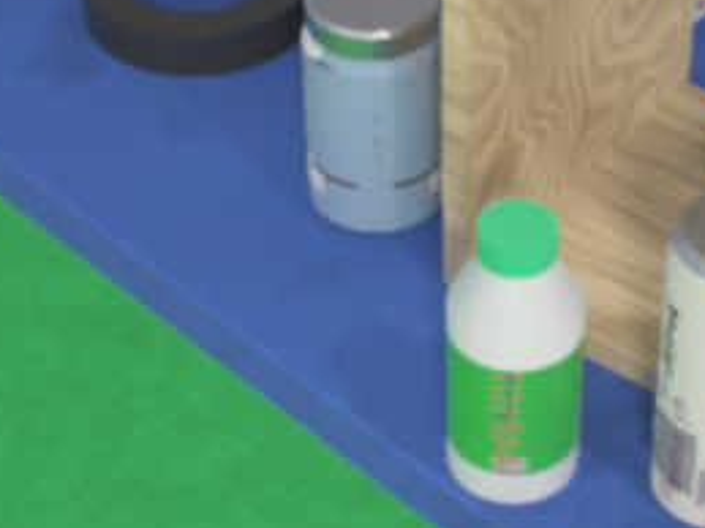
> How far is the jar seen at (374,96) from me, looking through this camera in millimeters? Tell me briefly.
The distance between the lens and the jar seen at (374,96) is 980mm.
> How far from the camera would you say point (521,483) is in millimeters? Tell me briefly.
The camera is separated from point (521,483) by 907mm.
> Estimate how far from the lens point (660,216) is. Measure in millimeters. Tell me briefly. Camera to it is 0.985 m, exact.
The depth of point (660,216) is 985mm.
